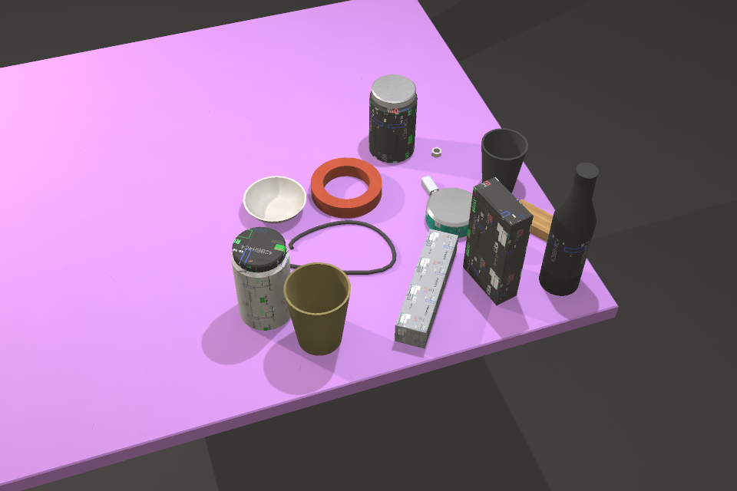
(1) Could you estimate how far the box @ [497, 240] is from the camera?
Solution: about 1.29 m
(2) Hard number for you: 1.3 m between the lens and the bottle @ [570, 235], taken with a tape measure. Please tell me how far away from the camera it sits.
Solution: 1.3 m
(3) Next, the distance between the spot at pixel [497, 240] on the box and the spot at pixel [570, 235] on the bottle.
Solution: about 0.1 m
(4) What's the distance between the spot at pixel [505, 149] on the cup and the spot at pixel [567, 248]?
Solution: about 0.27 m
